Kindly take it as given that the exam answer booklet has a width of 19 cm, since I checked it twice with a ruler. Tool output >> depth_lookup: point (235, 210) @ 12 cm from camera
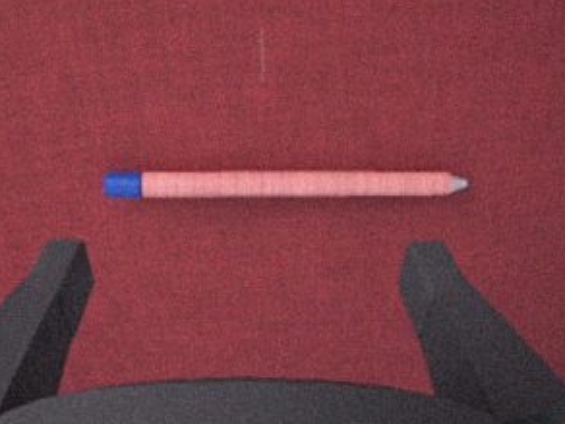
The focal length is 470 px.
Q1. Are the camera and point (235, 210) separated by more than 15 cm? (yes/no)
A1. no

